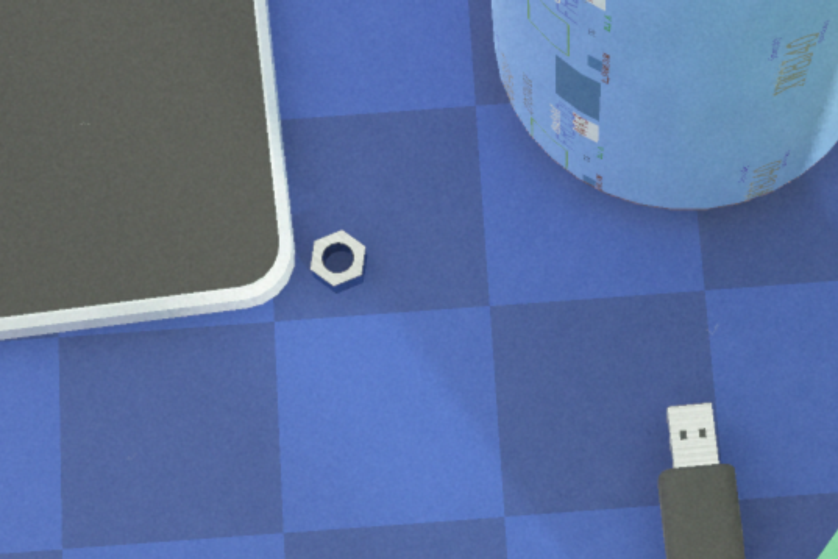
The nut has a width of 1.1 cm.
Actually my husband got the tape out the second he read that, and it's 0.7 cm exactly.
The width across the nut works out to 0.7 cm.
